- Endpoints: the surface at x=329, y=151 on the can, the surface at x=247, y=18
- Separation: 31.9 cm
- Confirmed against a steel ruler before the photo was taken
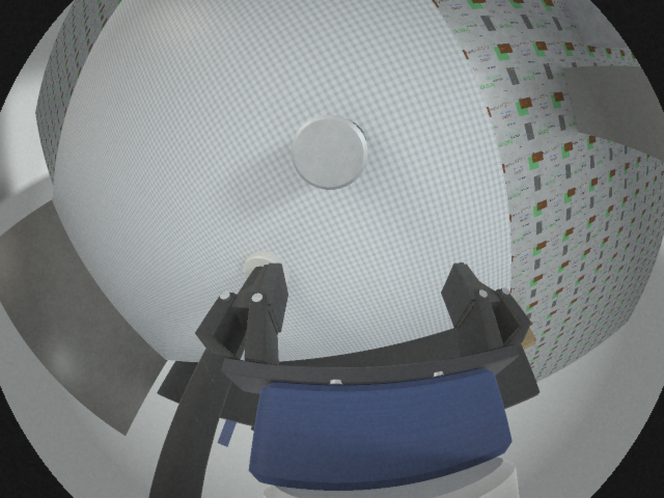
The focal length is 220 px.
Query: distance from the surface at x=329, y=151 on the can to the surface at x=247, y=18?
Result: 31.9 cm.
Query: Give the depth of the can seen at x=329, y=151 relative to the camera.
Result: Approx. 21.6 cm.
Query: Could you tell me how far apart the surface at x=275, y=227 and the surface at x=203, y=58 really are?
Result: Approx. 36.7 cm.
